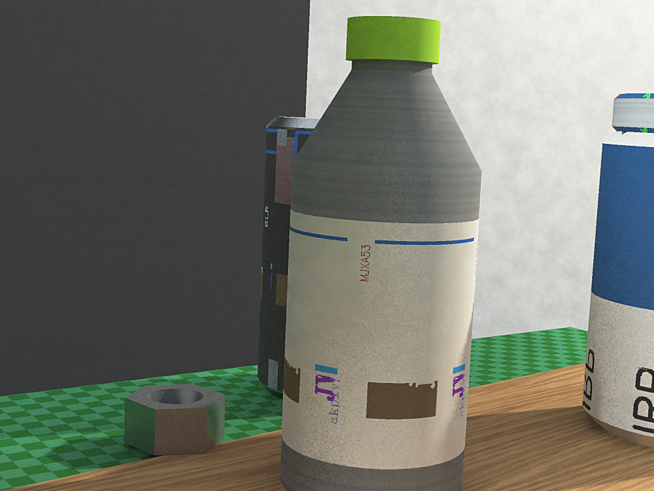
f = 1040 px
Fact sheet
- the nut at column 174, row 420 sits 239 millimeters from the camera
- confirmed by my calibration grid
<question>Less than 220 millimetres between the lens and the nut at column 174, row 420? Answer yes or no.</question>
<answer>no</answer>
